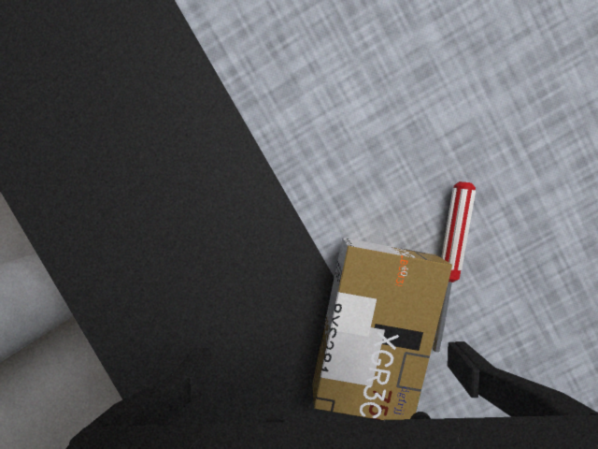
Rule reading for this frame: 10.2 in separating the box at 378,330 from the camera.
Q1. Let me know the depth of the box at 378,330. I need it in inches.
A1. 10.2 in.

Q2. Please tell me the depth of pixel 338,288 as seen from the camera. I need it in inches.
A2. ~10.1 in.

